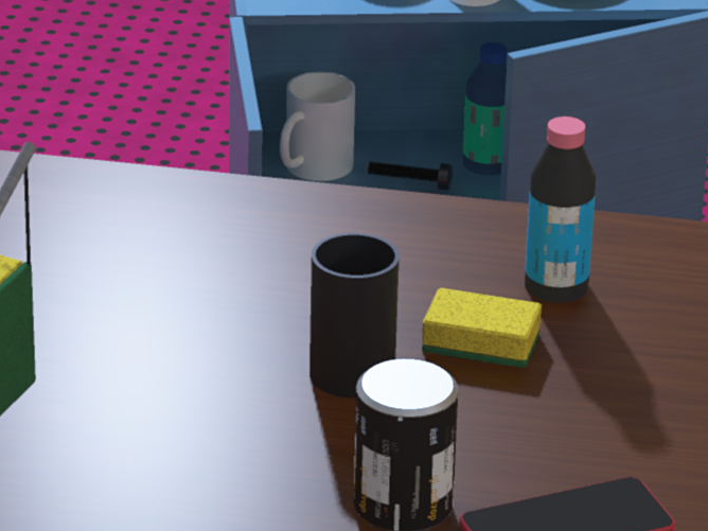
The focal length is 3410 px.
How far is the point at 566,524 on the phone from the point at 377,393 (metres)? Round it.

Approximately 0.2 m

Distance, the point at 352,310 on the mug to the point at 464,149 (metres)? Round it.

Approximately 1.3 m

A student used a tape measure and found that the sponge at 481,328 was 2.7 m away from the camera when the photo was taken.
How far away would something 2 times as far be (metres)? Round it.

5.4 m

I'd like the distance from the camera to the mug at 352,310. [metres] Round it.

Approximately 2.6 m

